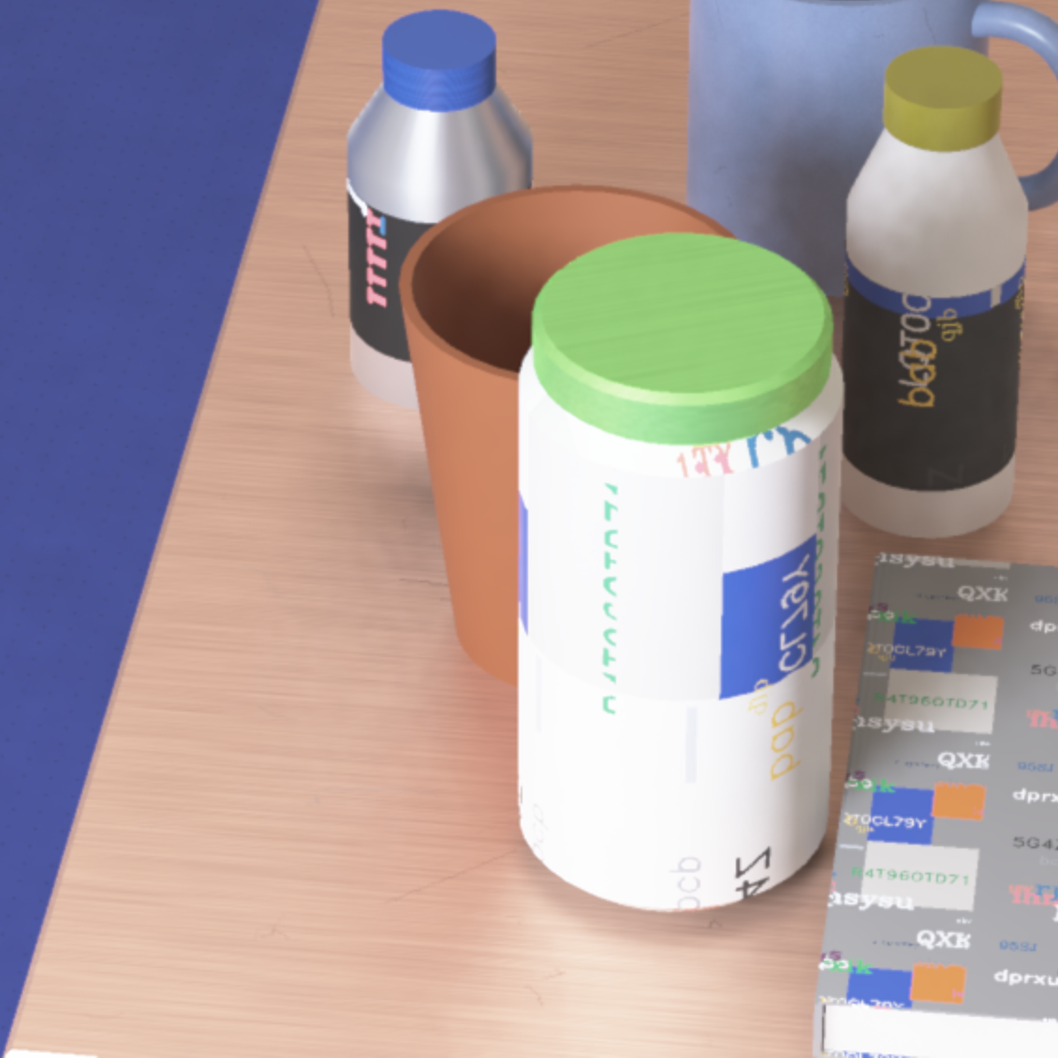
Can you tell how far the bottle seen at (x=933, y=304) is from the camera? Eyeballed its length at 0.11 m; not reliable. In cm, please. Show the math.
Physical size ≈ 13.4 cm
Opposite edges: (922, 537), (945, 45)
Size in pixels = √((945 - 922)² + (537 - 45)²) = 493 px
Focal length ≈ 6490 px
Distance from the camera = focal length · physical size / size in pixels = 6490 · 13.4 / 493 = 176.4 cm
